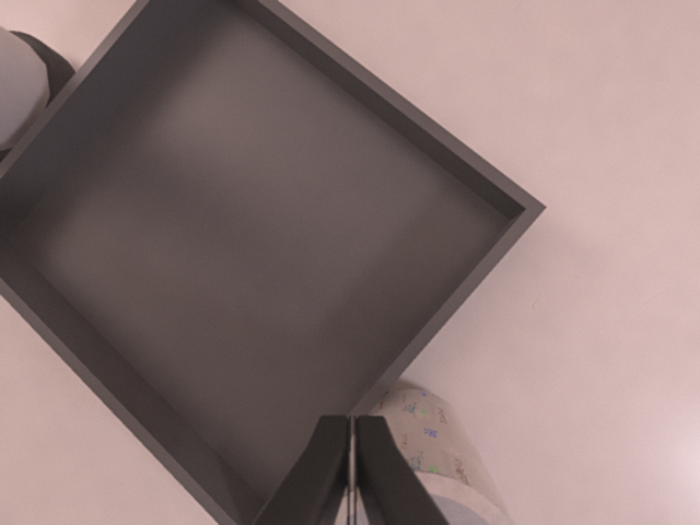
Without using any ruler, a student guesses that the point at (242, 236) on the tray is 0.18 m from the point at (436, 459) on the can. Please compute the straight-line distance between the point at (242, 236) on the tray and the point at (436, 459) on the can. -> Roughly 0.174 m.
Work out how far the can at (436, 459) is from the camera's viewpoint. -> Roughly 0.135 m.
